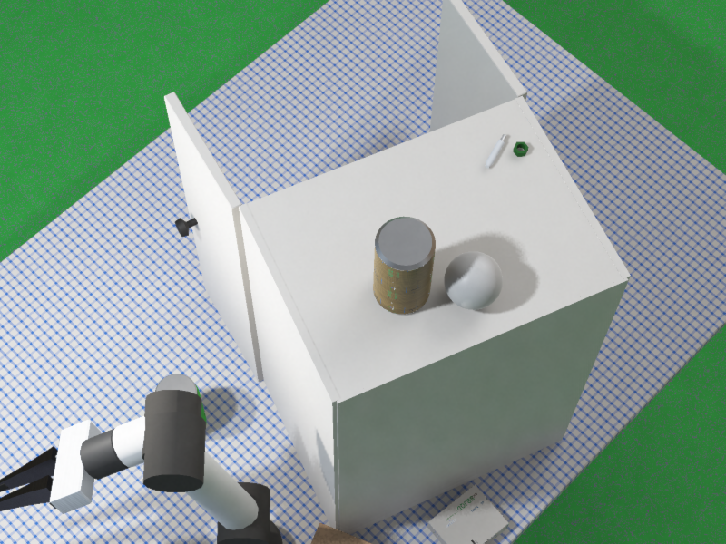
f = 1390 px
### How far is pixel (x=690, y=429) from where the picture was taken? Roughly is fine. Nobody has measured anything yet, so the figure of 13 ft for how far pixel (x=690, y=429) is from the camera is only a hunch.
About 10 ft

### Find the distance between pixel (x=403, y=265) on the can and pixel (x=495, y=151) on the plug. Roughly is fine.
About 1 ft

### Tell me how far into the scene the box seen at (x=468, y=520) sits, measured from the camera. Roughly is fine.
About 7 ft

